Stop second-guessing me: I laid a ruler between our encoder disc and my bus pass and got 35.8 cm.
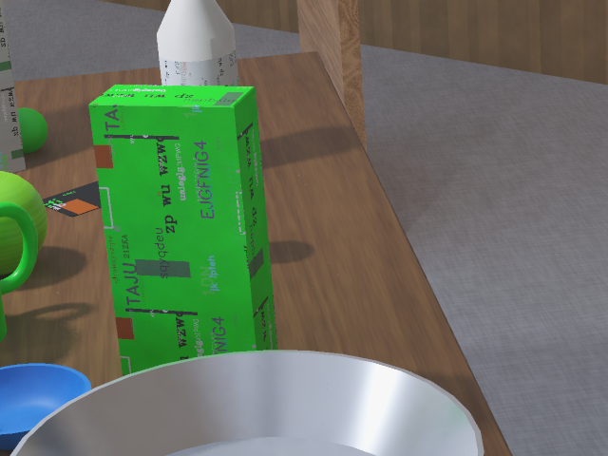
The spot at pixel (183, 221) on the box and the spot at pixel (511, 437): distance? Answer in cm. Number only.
125.9
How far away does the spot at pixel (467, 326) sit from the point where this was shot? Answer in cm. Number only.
246.2
